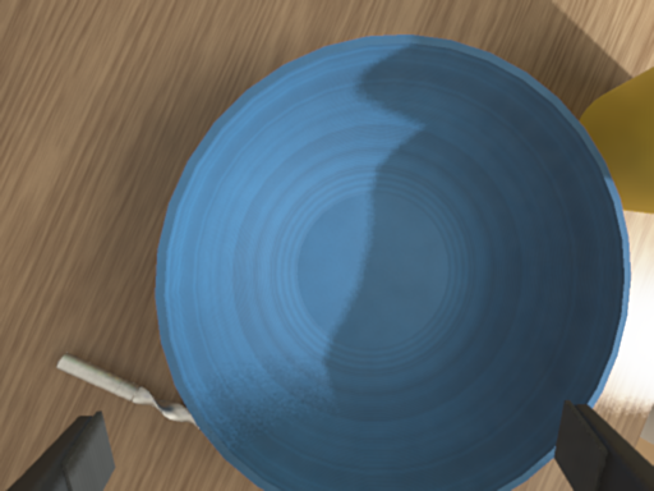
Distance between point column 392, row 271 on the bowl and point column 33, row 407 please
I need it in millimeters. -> 174 millimetres
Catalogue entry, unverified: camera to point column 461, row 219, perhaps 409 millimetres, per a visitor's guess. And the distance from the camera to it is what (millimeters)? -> 226 millimetres
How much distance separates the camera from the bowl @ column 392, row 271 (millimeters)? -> 225 millimetres
